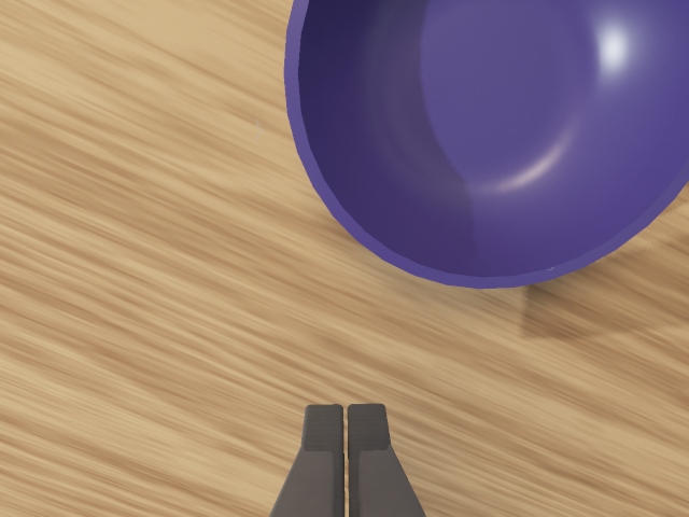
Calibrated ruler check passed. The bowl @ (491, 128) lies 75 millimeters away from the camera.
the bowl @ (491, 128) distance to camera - 75 millimeters
